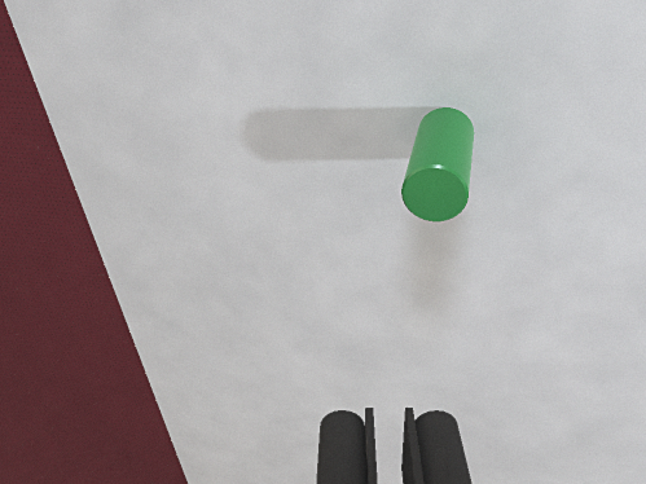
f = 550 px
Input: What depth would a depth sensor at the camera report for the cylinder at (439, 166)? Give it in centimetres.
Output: 23.9
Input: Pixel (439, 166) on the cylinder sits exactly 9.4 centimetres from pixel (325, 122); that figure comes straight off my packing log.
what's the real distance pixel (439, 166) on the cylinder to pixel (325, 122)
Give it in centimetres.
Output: 9.4
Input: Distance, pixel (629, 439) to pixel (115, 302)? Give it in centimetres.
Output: 161.1
